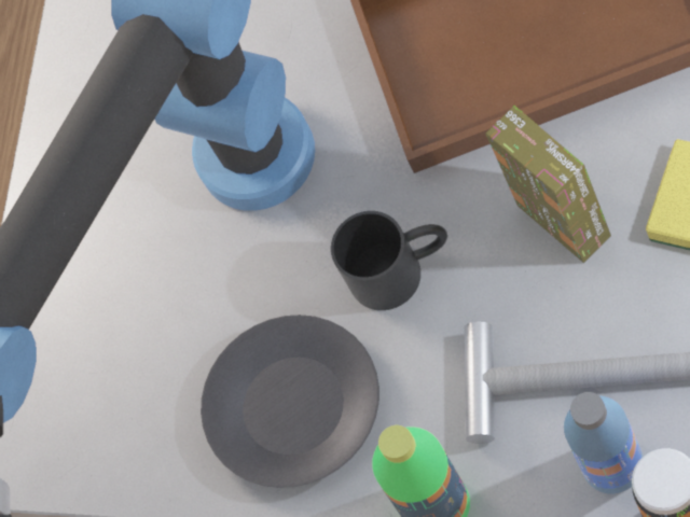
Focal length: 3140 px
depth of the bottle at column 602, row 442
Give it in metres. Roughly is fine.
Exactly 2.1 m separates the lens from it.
From what you told me, 2.1 m.
